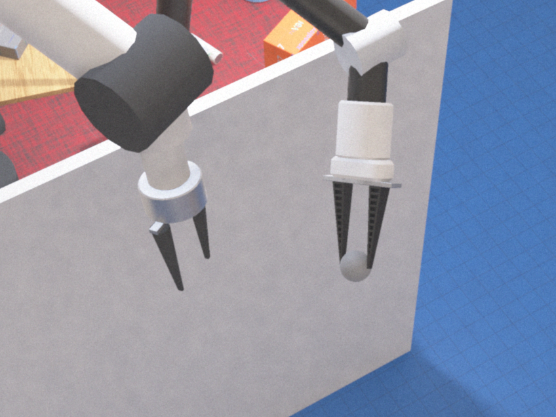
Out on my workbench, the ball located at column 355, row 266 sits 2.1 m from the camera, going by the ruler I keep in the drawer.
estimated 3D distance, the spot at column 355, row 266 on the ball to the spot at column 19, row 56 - 1.12 m
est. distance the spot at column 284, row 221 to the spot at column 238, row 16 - 0.55 m
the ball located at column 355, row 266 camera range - 2.1 m
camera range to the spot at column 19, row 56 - 2.83 m
